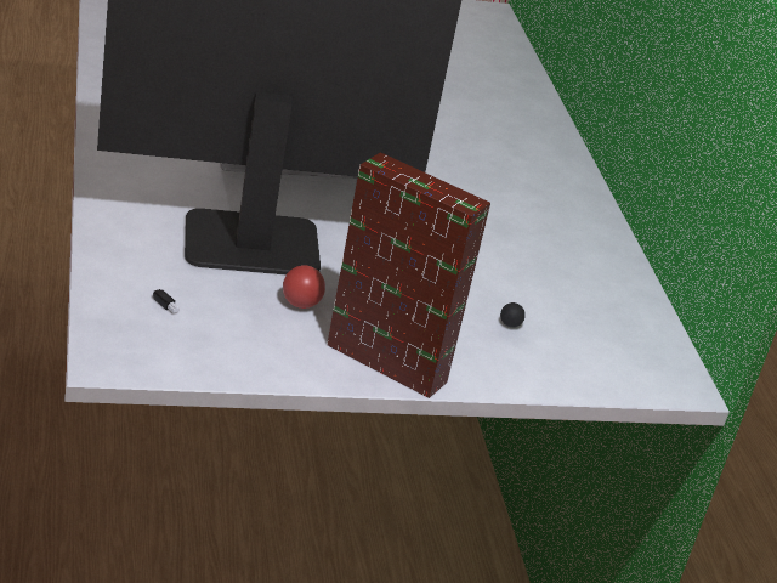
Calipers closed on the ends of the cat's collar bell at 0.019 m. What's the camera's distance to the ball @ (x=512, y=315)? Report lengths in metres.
2.3 m from the camera.
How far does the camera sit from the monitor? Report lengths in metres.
Somewhere near 2.3 m.
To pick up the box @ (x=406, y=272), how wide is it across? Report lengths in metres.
The box @ (x=406, y=272): about 0.2 m.
